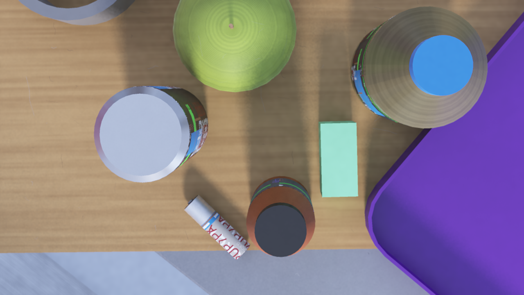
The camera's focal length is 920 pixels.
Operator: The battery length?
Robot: 5 cm, roughly.
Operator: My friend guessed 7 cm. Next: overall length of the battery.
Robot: Roughly 5 cm at its longest.
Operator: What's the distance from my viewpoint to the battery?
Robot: I'd say 63 cm.
